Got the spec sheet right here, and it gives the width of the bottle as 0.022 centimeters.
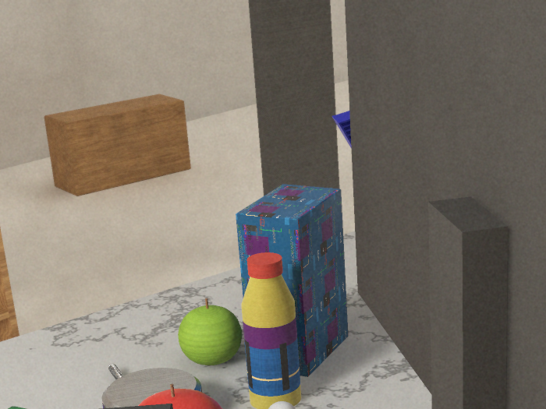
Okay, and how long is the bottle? ~13.3 centimeters.
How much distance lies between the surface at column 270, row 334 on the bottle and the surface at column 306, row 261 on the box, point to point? ~9 centimeters.
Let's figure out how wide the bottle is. It looks closer to 4.5 centimeters, so I'd double-check that 0.022 centimeters.
